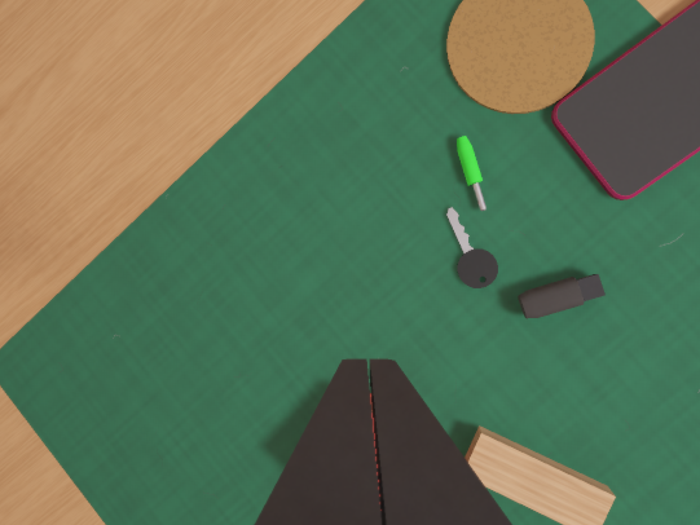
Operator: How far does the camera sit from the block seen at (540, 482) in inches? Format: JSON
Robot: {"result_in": 13.2}
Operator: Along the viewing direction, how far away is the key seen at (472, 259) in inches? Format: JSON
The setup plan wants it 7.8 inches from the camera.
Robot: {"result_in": 13.9}
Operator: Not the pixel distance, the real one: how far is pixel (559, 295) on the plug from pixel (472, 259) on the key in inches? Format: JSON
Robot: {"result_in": 2.2}
